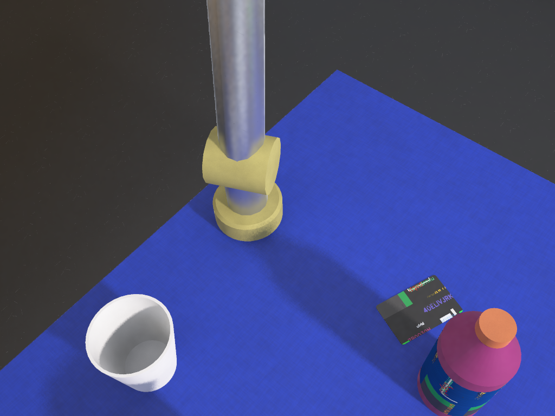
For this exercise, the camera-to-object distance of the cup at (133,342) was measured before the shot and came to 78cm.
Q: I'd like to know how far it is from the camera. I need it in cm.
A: 78
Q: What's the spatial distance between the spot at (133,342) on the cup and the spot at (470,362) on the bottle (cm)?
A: 45.1
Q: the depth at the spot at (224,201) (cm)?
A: 87.8
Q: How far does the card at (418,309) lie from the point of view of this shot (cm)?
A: 81.2
